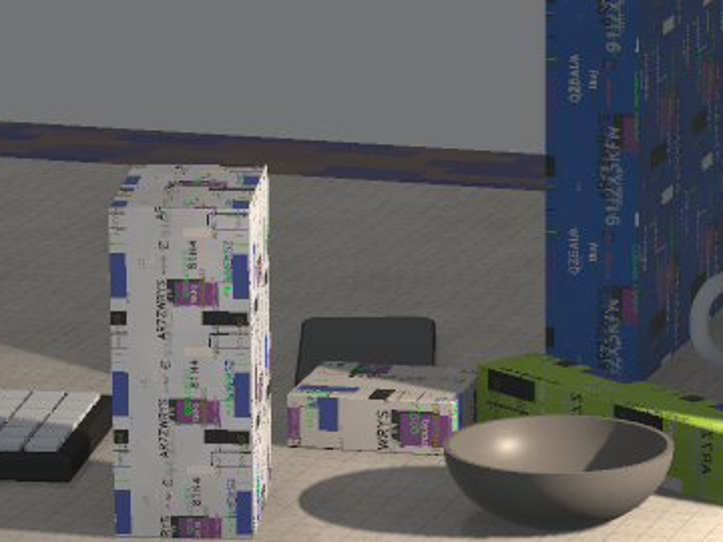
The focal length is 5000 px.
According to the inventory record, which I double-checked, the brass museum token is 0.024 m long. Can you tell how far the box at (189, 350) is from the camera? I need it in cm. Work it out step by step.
True span: about 18.6 cm
Opposite edges: (187, 164), (192, 536)
Apparent span = sqrt((192 - 187)^2 + (536 - 164)^2) = 372 px
Distance from the camera = focal length * true span / apparent span = 5000 * 18.6 / 372 = 250.0 cm
